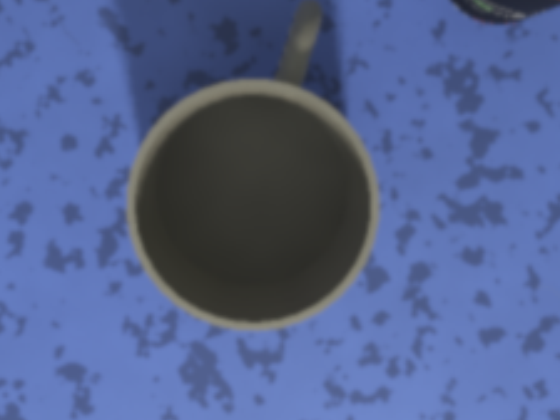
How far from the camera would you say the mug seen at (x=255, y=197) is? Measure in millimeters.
486 millimeters
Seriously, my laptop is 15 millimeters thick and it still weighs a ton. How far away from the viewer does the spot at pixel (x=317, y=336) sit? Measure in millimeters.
496 millimeters
